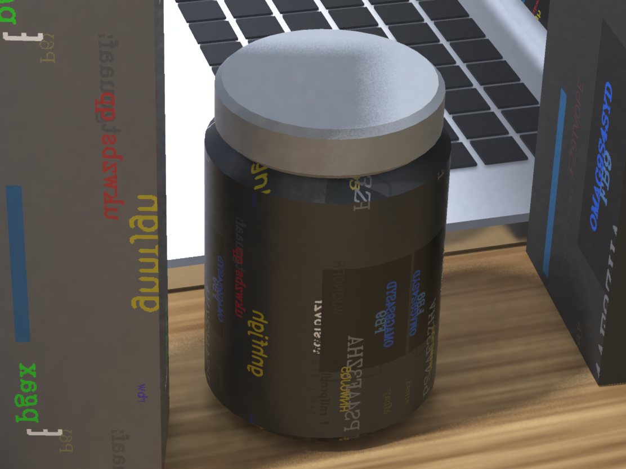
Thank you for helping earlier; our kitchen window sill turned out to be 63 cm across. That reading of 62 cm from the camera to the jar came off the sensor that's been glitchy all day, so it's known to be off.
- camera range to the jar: 55 cm.
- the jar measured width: 7 cm.
